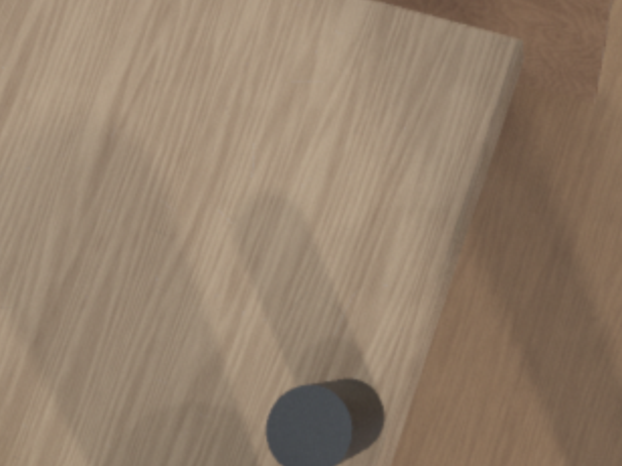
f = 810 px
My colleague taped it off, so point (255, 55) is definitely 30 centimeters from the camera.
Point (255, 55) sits 30 centimeters from the camera.
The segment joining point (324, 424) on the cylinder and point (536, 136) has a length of 62 centimeters.
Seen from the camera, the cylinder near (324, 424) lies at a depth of 22.9 centimeters.
